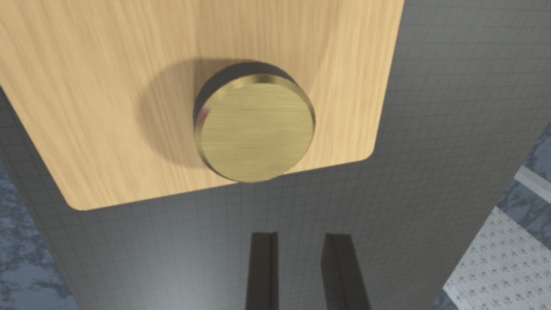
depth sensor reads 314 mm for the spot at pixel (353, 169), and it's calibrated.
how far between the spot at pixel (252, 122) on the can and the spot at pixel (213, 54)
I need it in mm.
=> About 55 mm
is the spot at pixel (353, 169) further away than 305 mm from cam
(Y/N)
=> Y
